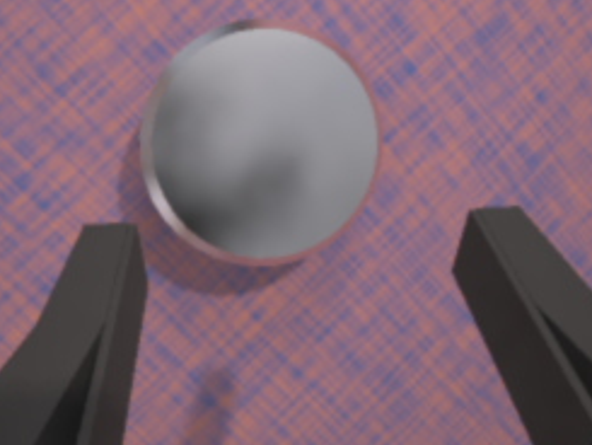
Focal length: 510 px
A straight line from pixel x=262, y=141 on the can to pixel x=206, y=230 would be 0.035m long.
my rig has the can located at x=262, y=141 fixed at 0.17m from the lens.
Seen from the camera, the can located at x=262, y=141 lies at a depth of 0.17m.
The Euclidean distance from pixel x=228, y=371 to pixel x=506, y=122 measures 0.161m.
